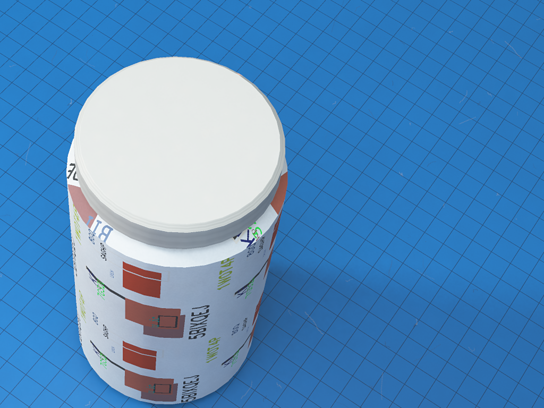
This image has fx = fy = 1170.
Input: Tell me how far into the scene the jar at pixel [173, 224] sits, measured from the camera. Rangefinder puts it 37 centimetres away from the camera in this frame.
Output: 37 centimetres
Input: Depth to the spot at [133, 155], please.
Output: 38.1 centimetres
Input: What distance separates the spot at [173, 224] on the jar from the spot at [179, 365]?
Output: 10.3 centimetres
